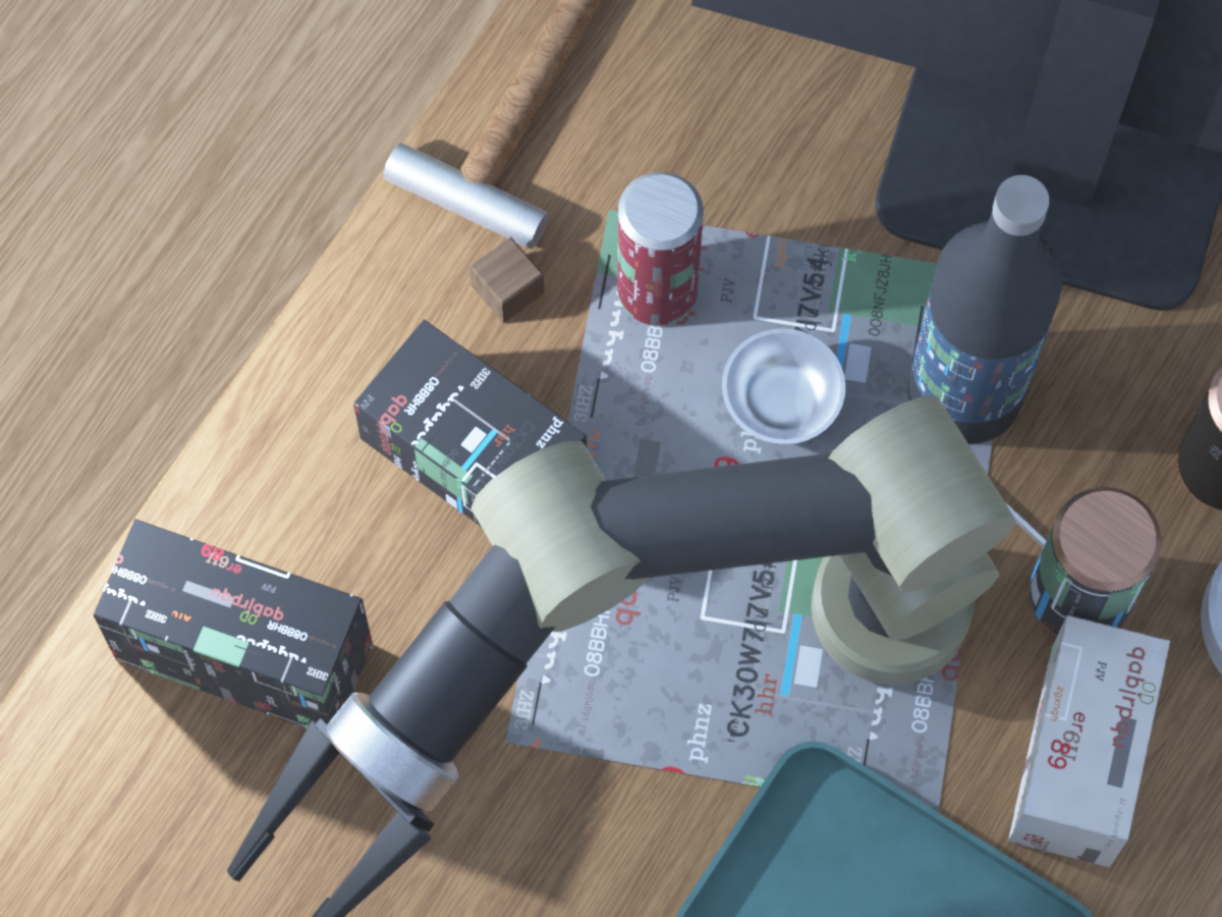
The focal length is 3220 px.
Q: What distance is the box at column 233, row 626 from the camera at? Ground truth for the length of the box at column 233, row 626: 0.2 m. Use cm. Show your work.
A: Physical span ≈ 20.0 cm (from the question)
Edges: (107, 582), (361, 672)
Span in the image = sqrt((361 - 107)^2 + (672 - 582)^2) = 269 px
Depth = focal length * physical span / span in the image = 3220 * 20.0 / 269 = 239.4 cm
